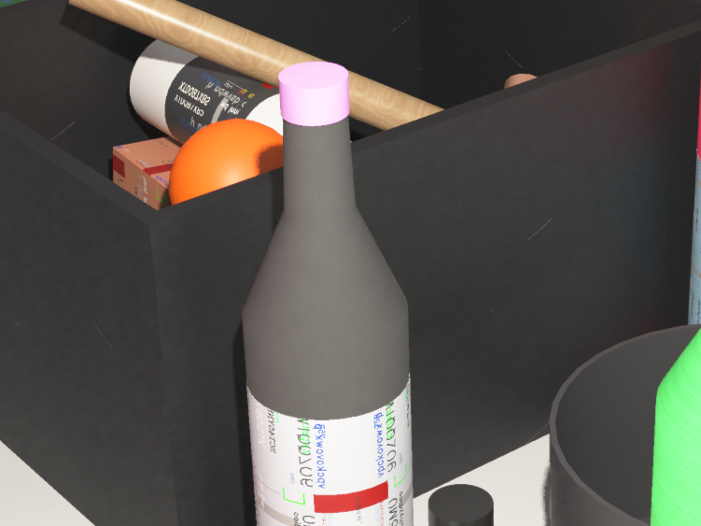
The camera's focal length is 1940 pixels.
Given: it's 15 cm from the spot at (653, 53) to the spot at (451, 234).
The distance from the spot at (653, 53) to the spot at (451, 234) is 15 cm.
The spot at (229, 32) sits 105 cm from the camera.
